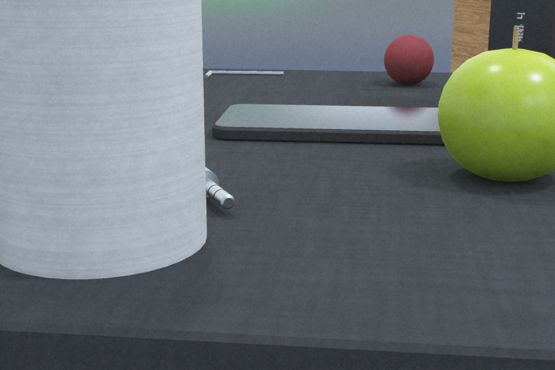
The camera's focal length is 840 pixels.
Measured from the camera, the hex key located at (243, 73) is 28.7 in away.
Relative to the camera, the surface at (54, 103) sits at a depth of 10.6 in.
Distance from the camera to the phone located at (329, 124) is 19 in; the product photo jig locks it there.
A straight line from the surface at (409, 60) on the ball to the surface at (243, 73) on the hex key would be 5.8 in long.
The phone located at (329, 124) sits 19 in from the camera.
